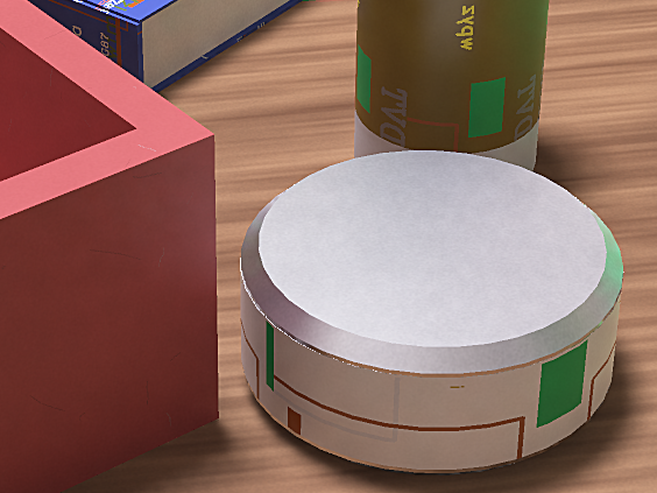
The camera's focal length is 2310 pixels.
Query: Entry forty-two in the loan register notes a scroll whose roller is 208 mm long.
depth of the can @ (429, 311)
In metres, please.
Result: 0.495 m
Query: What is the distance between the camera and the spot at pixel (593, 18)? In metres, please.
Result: 0.674 m
